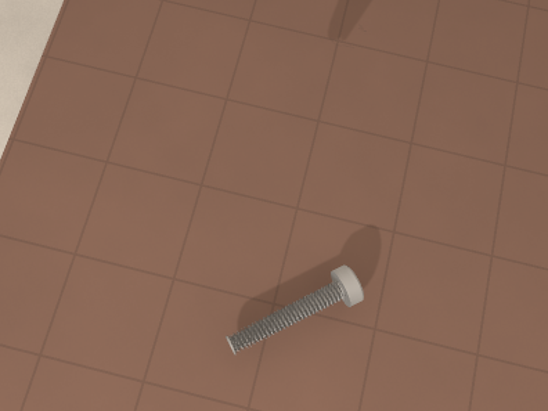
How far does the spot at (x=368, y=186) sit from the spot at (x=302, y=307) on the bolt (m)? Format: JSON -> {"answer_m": 0.061}
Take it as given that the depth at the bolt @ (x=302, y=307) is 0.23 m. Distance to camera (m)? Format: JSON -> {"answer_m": 0.23}
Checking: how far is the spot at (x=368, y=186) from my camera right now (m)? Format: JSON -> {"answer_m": 0.257}
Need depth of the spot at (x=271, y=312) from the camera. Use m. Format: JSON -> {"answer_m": 0.24}
